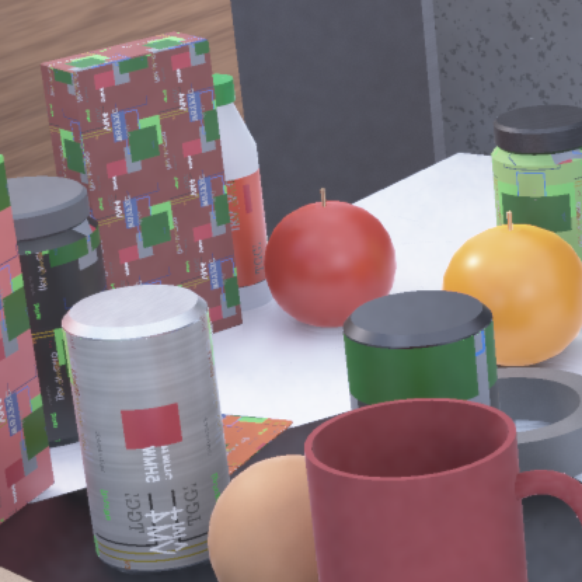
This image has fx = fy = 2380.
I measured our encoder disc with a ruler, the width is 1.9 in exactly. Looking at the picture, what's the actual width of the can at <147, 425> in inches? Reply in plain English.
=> About 2.5 in.
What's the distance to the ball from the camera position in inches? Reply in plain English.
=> I'd say 39.4 in.
